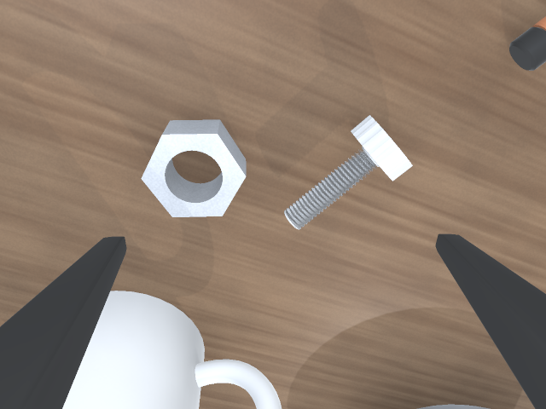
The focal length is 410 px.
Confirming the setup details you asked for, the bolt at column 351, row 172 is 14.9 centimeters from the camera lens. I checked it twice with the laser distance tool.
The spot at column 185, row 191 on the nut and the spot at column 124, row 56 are 5.2 centimeters apart.
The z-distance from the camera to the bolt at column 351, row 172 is 14.9 centimeters.
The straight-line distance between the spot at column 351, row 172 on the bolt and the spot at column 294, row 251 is 5 centimeters.
